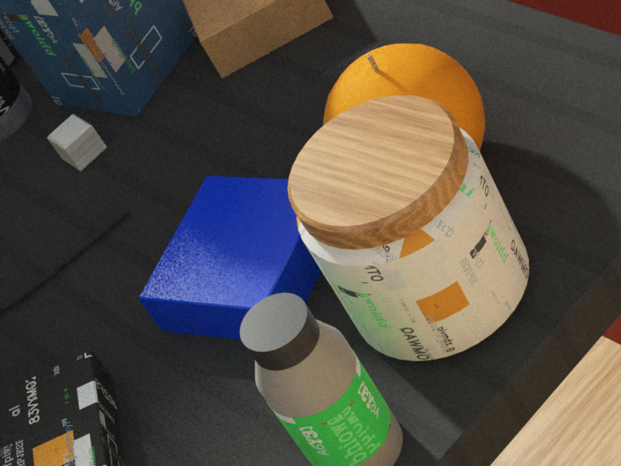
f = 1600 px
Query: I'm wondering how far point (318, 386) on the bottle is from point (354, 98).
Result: 16.7 cm
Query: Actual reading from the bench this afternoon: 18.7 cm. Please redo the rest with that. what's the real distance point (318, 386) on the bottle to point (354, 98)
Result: 18.7 cm
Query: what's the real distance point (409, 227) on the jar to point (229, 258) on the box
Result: 16.2 cm
